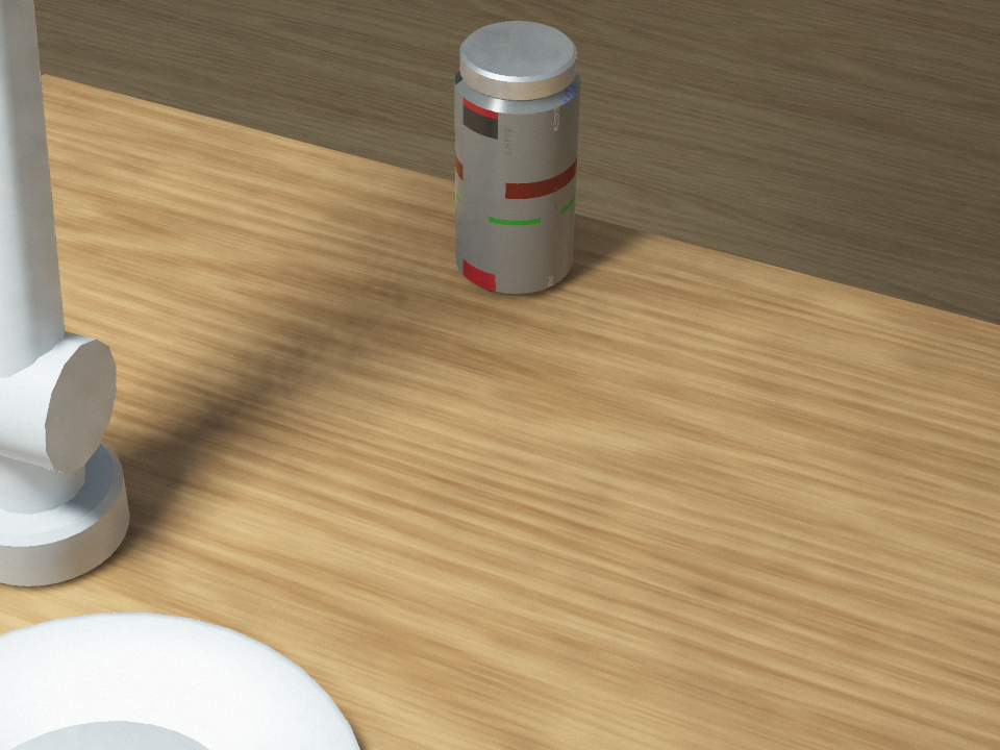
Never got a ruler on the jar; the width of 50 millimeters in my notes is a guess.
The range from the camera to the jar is 1007 millimeters.
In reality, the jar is 67 millimeters wide.
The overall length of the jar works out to 155 millimeters.
